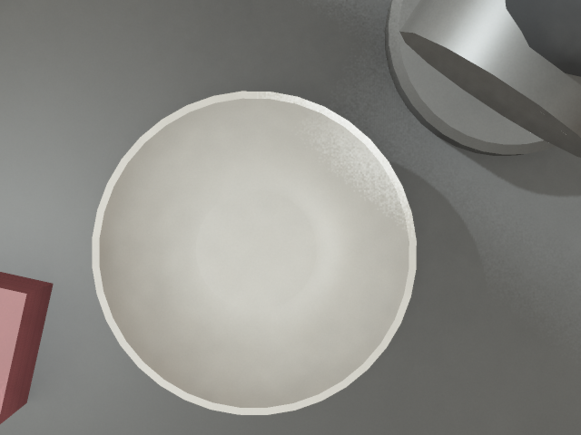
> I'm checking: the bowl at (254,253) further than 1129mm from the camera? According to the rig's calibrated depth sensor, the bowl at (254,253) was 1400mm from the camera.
yes
